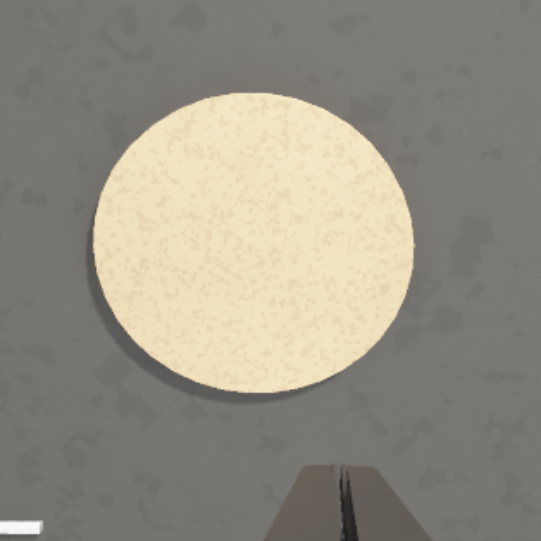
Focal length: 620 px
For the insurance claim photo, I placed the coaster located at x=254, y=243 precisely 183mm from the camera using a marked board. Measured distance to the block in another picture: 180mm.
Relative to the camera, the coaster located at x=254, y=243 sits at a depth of 183mm.
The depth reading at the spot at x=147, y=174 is 176mm.
